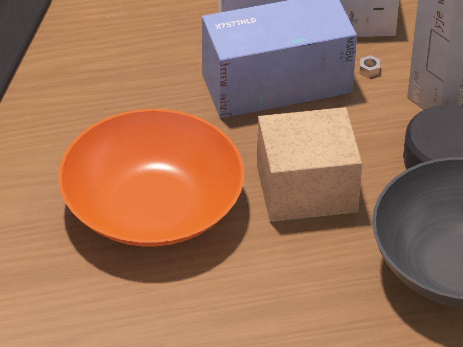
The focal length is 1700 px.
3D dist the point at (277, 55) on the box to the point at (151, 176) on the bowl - 0.16 m
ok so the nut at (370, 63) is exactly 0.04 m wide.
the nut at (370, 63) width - 0.04 m
